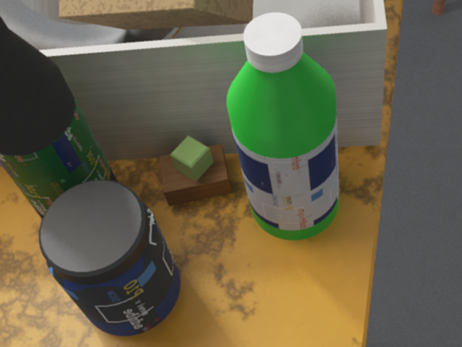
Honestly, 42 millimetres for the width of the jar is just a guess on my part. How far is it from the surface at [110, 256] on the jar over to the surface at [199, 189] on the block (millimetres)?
Taking depth into account, the surface at [110, 256] on the jar and the surface at [199, 189] on the block are 125 millimetres apart.

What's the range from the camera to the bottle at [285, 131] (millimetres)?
Measured from the camera, the bottle at [285, 131] is 385 millimetres away.

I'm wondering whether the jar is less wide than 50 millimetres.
no

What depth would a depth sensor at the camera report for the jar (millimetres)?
The jar sits 392 millimetres from the camera.

